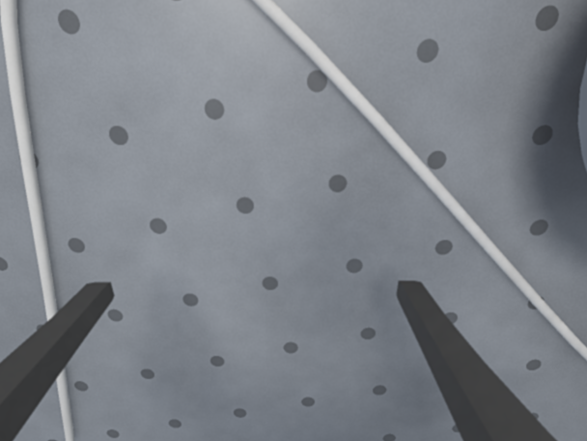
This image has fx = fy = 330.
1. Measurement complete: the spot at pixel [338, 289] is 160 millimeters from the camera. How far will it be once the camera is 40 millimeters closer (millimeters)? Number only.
120
